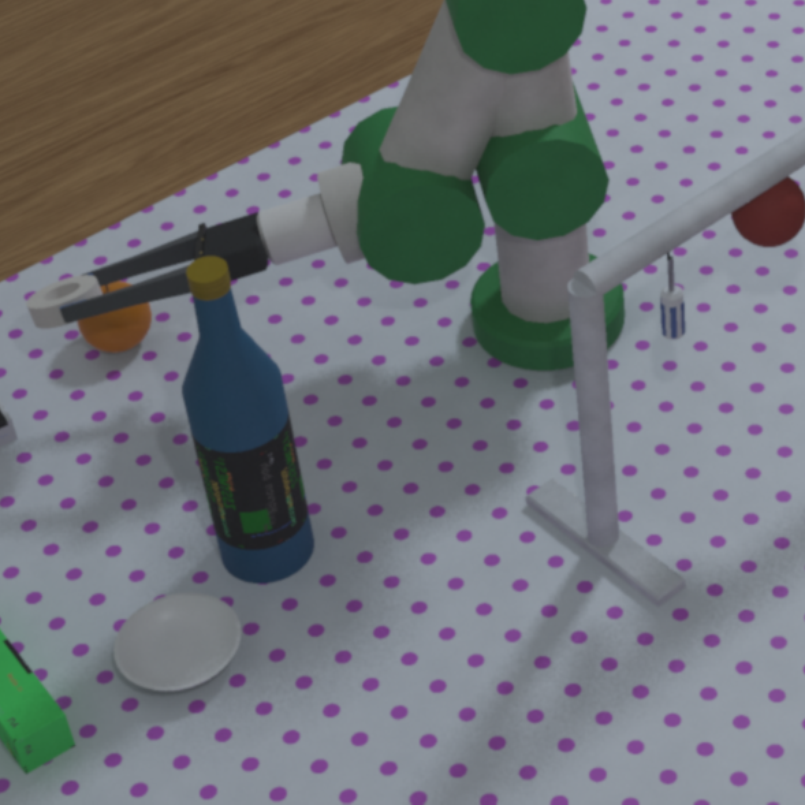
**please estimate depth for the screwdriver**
The camera sees the screwdriver at a depth of 1.73 meters.

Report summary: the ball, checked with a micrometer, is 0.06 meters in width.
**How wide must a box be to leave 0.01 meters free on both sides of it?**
That comes to 0.08 meters.

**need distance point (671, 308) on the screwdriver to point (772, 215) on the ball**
Measured point to point, point (671, 308) on the screwdriver and point (772, 215) on the ball are 0.11 meters apart.

